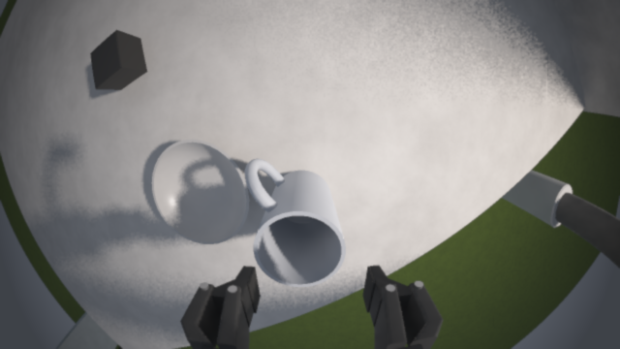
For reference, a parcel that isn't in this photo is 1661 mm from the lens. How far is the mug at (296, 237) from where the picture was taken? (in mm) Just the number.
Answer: 234
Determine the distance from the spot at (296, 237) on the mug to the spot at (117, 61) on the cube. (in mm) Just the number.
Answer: 273
